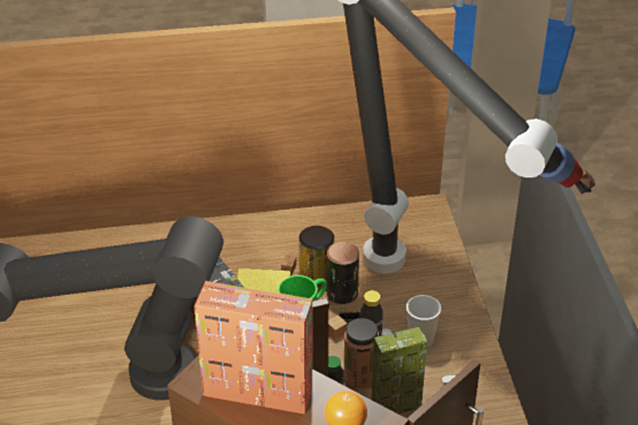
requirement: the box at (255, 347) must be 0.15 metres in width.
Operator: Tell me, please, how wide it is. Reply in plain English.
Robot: Around 0.18 metres across.
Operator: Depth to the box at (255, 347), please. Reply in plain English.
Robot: 1.94 metres.
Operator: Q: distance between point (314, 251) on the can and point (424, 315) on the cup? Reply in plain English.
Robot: Roughly 0.26 metres in a straight line.
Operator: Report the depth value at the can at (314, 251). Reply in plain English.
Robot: Looks like 2.58 metres.
